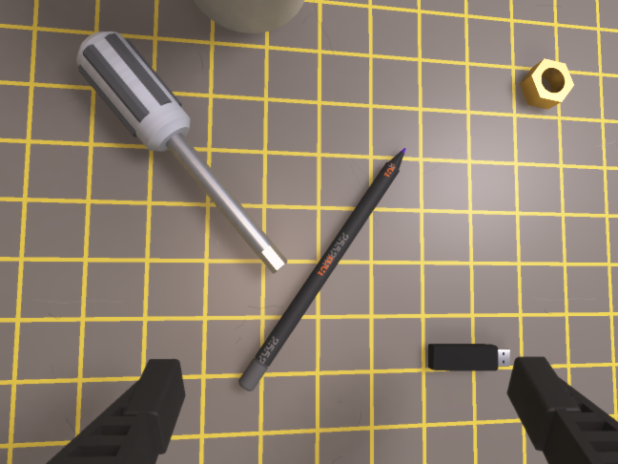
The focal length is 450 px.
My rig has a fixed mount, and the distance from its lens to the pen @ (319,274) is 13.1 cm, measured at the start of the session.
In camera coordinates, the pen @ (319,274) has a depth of 13.1 cm.
